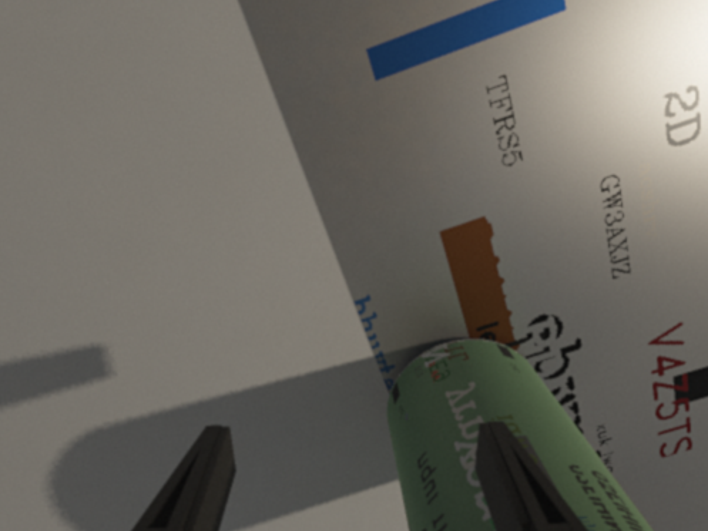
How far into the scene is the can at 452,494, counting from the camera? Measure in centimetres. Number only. 14.1
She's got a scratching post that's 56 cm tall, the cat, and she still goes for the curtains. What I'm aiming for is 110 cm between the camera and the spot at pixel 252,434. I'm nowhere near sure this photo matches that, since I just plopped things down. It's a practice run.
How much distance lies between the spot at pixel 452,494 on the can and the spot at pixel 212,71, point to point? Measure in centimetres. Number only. 16.4
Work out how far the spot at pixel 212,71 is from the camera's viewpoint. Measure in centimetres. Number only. 16.1
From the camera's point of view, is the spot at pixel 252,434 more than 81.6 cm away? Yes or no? no
